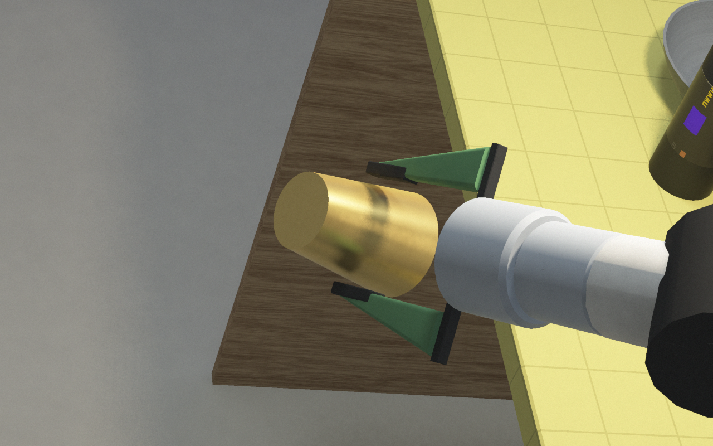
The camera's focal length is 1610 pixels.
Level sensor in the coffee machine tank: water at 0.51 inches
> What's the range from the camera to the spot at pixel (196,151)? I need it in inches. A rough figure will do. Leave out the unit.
101
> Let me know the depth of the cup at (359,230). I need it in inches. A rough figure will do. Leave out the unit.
39
